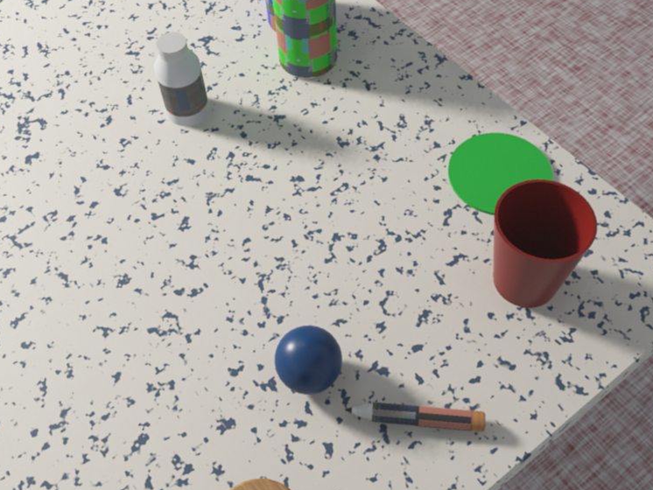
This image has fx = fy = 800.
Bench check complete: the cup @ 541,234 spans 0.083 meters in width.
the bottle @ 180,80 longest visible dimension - 0.105 meters
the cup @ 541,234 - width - 0.083 meters
